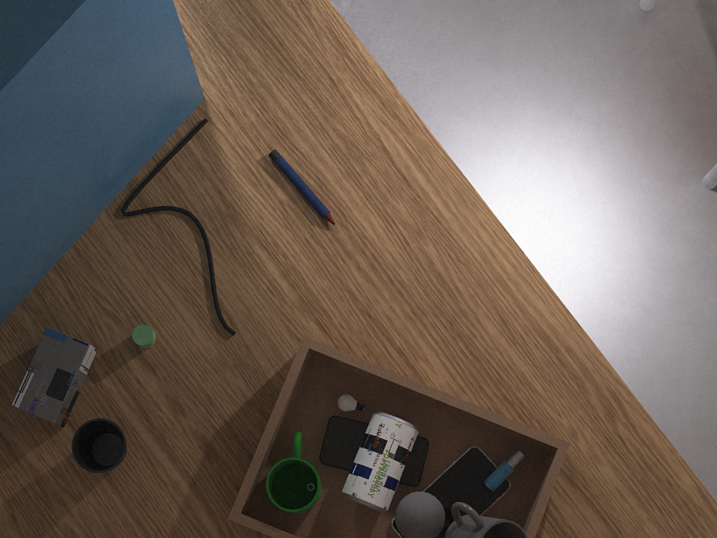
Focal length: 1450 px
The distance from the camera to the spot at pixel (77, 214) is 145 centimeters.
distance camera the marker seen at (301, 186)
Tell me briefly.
151 centimeters.
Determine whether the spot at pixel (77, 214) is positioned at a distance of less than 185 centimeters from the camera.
Yep.
